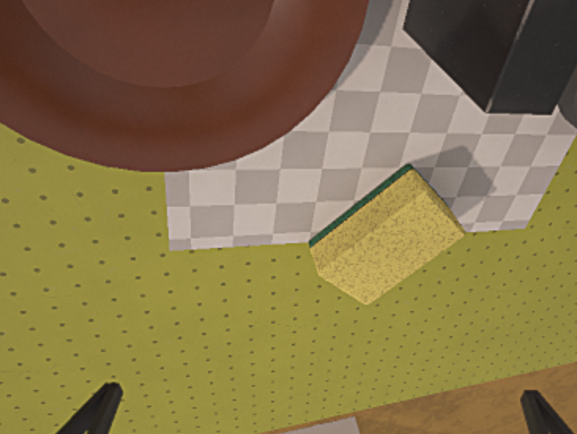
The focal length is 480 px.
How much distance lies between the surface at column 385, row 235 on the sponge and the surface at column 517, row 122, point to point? About 11.2 centimeters
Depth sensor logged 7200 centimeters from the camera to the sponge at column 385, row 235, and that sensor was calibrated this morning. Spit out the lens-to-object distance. 7200 centimeters can't be right. It looks like about 28.7 centimeters.
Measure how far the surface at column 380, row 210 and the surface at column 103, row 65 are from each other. About 16.4 centimeters
